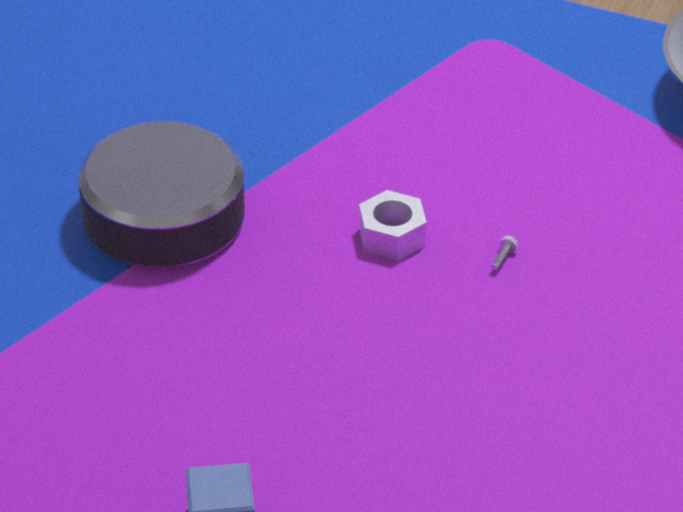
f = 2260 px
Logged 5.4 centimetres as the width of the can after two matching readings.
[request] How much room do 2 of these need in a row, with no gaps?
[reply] Going by the figure you gave, it's 10.8 centimetres.
